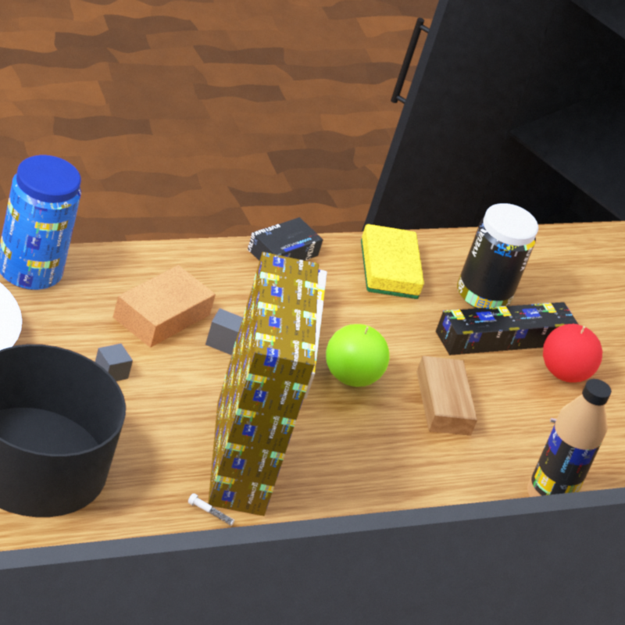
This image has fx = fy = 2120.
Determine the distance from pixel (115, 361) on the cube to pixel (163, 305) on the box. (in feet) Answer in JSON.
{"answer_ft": 0.4}

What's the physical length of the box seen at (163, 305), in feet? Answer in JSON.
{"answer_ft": 0.4}

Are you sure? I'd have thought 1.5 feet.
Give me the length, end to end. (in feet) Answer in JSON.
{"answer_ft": 0.4}

